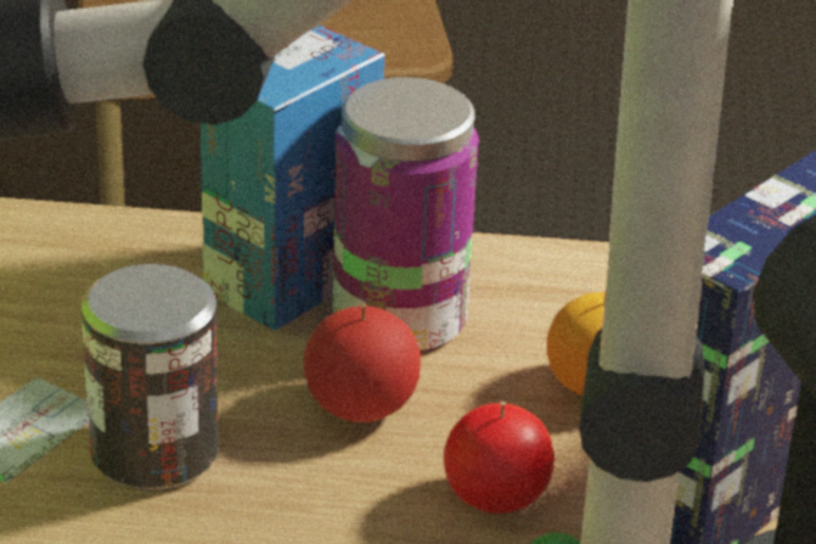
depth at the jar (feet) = 4.3
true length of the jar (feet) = 0.5
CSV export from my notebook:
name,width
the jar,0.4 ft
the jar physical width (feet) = 0.4
